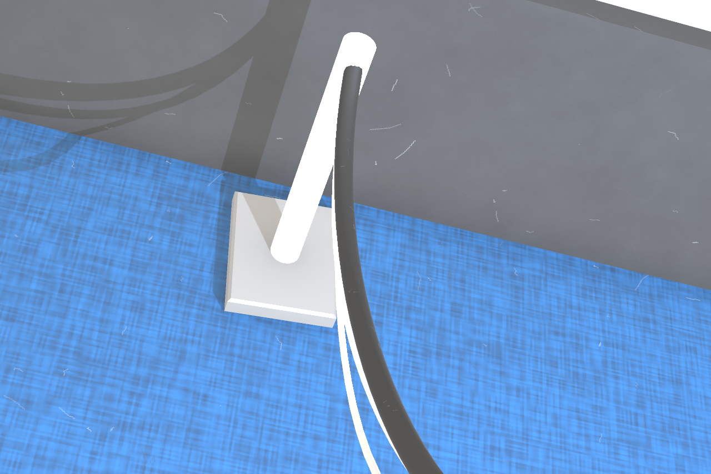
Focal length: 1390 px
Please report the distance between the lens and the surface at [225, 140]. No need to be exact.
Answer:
The depth of the surface at [225, 140] is 103 centimeters.
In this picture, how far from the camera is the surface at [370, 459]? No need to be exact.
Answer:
The surface at [370, 459] sits 64 centimeters from the camera.
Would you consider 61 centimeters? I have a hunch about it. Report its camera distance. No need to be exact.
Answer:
The z-distance from the camera to the surface at [370, 459] is 64 centimeters.
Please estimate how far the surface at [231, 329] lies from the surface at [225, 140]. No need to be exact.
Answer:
The surface at [231, 329] and the surface at [225, 140] are 15 centimeters apart.
